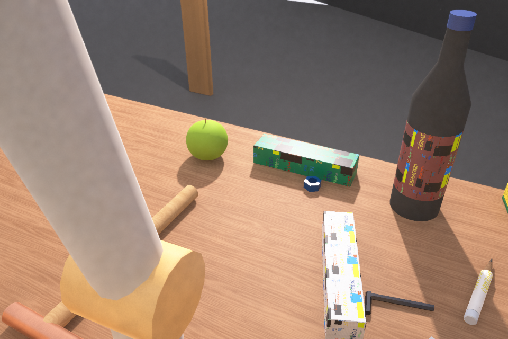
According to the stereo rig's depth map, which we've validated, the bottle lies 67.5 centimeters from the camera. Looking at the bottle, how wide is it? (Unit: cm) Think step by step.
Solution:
Distance = 67.5 cm (given)
Opposite edges: (410, 106), (465, 122)
Span in the image = sqrt((465 - 410)^2 + (122 - 106)^2) = 57 px
Focal length: about 450 px
Actual span = distance * span in the image / focal length = 67.5 * 57 / 450 = 8.6 cm
